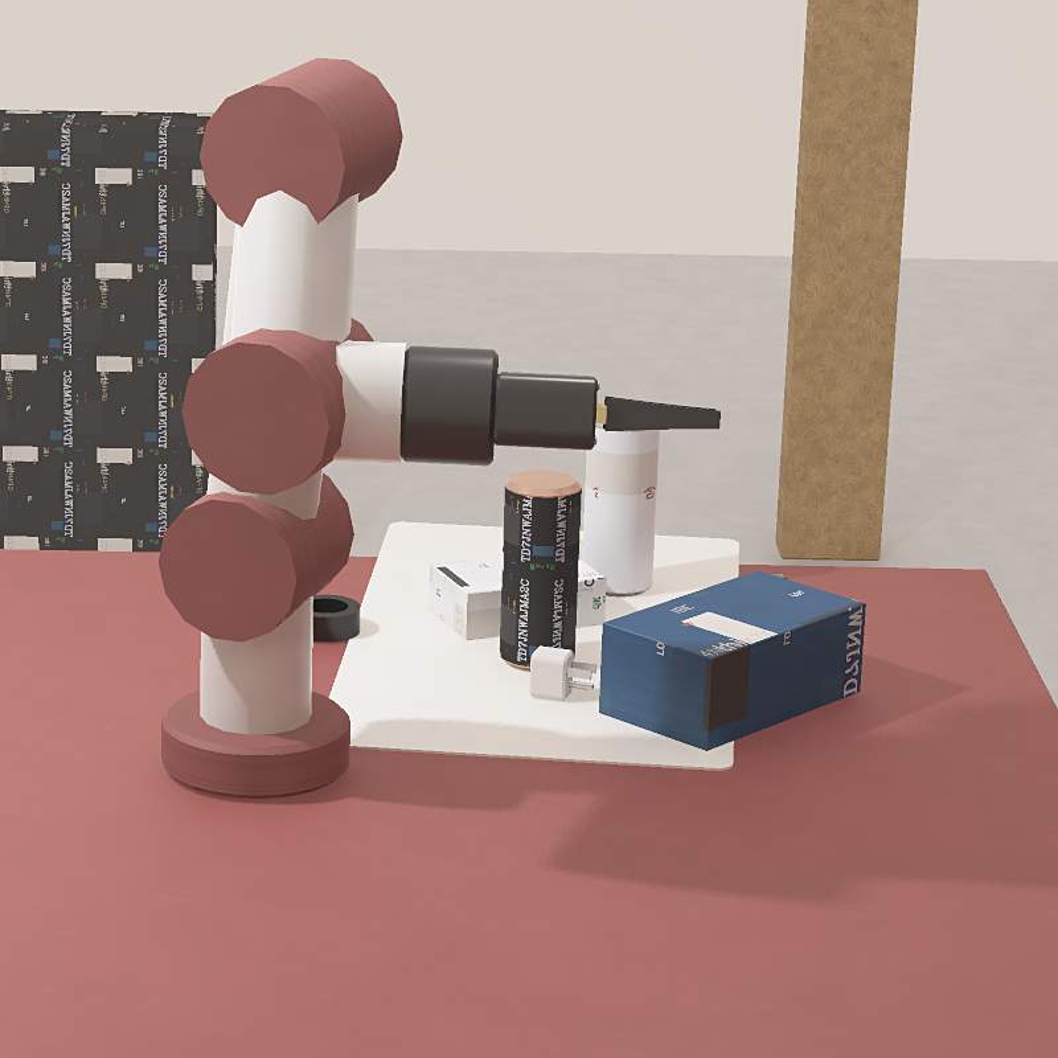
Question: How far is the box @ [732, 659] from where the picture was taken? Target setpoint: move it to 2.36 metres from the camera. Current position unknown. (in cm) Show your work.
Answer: True size ≈ 19.5 cm
Opposite edges: (600, 705), (864, 615)
Apparent size = sqrt((864 - 600)^2 + (705 - 615)^2) = 279 px
Focal length ≈ 3390 px
Depth = focal length * true size / apparent size = 3390 * 19.5 / 279 = 236.9 cm
